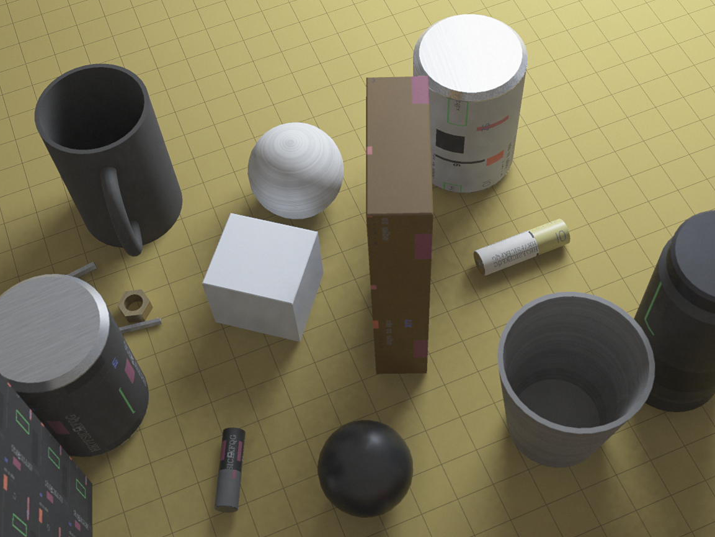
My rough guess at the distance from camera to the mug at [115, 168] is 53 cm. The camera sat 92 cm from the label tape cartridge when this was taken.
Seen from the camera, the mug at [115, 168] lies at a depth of 64.4 cm.
